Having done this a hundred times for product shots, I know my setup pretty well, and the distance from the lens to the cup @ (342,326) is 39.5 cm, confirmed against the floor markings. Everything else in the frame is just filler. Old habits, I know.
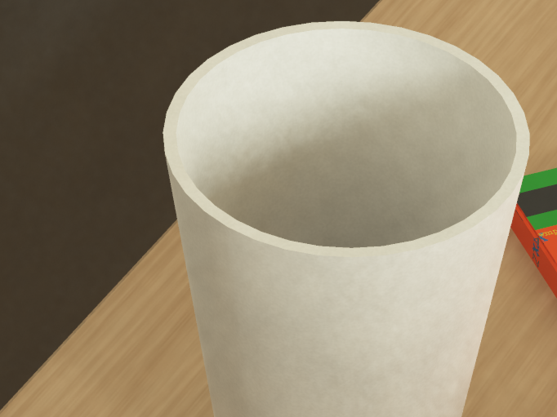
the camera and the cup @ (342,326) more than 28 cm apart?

Yep.

